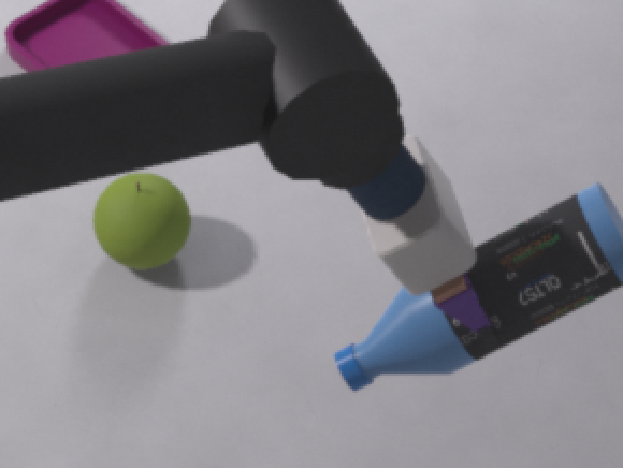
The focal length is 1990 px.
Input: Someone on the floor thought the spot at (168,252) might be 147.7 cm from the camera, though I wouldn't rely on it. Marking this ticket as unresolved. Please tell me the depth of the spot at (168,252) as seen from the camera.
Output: 171.2 cm
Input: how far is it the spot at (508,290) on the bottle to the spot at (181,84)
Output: 30.5 cm
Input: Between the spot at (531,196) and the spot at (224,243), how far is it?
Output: 28.2 cm
